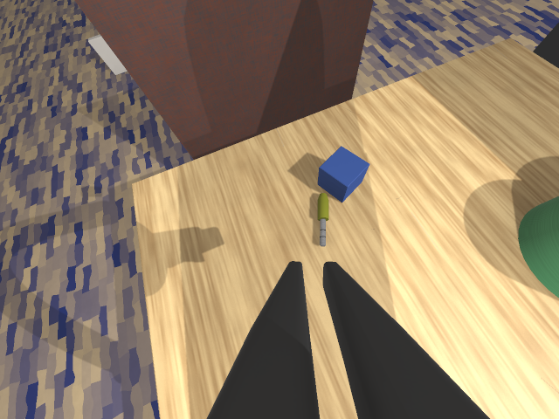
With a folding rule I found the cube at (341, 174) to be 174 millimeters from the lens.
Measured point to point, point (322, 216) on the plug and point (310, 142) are 86 millimeters apart.
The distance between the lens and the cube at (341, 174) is 174 millimeters.
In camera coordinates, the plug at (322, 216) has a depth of 181 millimeters.
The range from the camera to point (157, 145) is 1007 millimeters.
